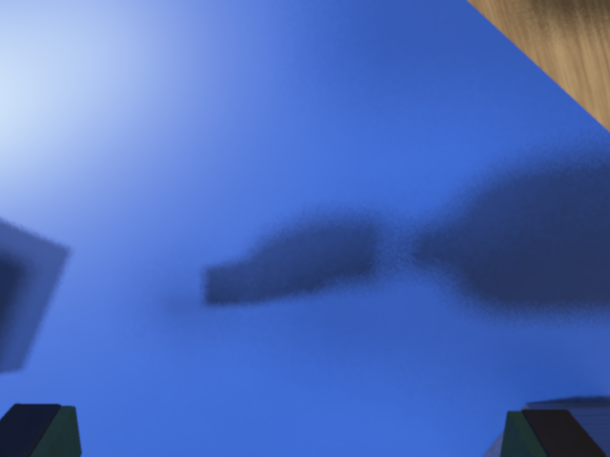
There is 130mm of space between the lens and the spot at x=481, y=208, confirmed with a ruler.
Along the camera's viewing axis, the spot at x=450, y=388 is 146mm out.
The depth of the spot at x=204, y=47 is 116mm.
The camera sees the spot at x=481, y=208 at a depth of 130mm.
